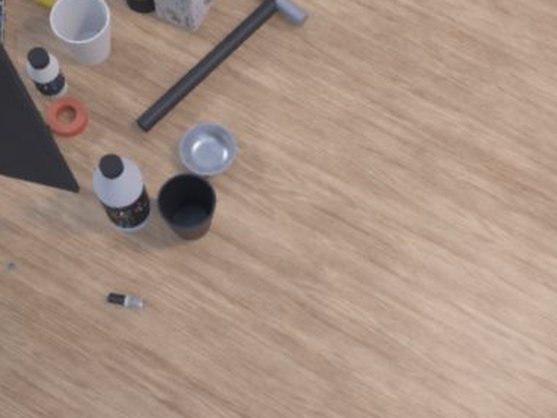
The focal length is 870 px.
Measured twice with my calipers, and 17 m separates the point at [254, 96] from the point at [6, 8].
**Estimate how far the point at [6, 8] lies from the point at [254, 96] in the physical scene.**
I think there's been a mix-up: it looks like 16.6 in, not 17 m.

